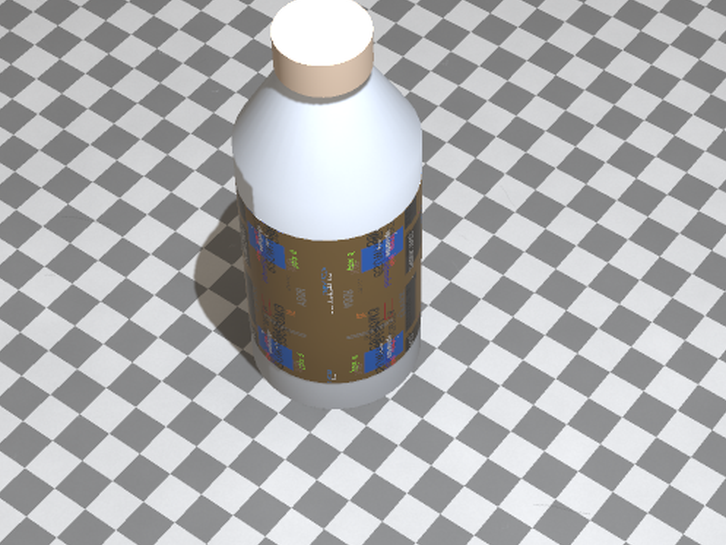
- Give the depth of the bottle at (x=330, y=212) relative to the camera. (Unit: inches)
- about 23.6 in
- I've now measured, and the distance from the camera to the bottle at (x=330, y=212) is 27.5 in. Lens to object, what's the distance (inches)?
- 27.5 in
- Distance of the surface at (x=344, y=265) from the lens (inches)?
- about 28.4 in
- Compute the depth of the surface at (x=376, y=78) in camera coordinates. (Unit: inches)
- about 27.4 in
